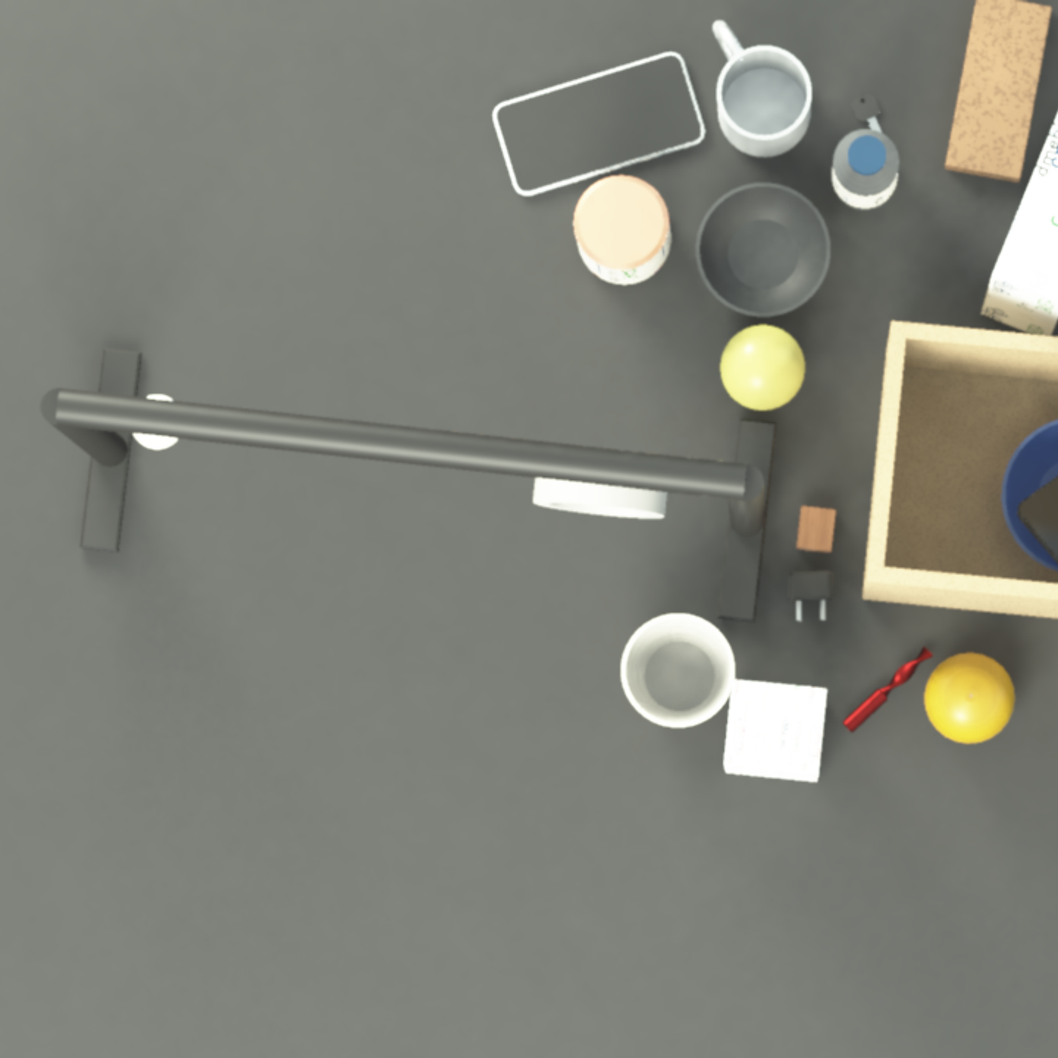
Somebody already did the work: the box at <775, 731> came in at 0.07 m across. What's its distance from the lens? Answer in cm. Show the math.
Actual size = 7.0 cm, as given
Edge pixels: (729, 726), (820, 735)
Size in the image = √((820 - 729)² + (735 - 726)²) = 91 px
Focal length ≈ 6560 px
Distance from the camera = focal length × actual size / size in the image = 6560 × 7.0 / 91 = 504.6 cm
